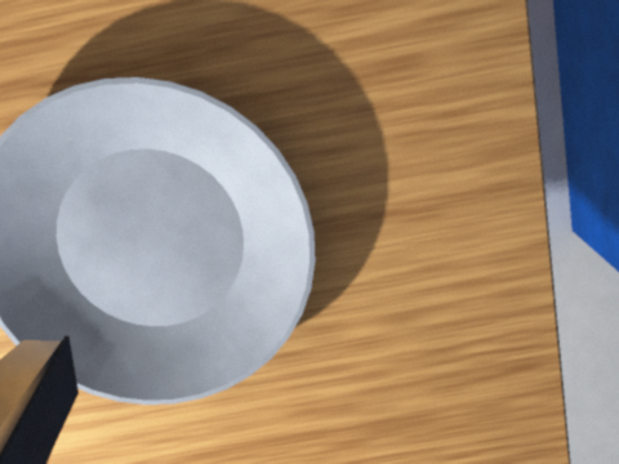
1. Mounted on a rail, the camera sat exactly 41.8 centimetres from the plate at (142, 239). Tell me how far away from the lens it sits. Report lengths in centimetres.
41.8 centimetres
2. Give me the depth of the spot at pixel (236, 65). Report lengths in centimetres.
39.1 centimetres
